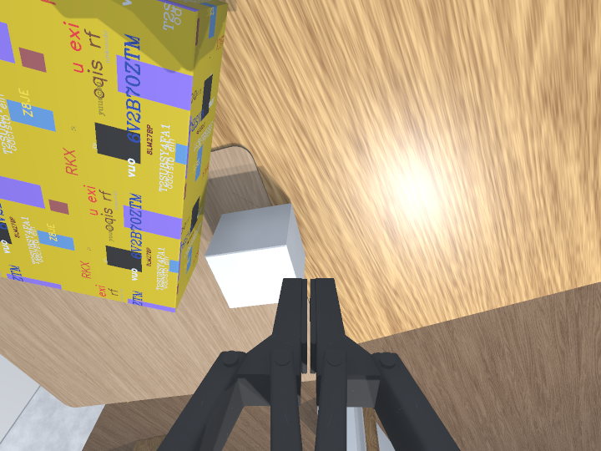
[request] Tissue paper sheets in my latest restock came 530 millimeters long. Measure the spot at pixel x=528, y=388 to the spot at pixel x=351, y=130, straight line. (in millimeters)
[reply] 1881 millimeters
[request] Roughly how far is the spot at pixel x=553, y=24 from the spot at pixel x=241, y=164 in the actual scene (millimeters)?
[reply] 225 millimeters
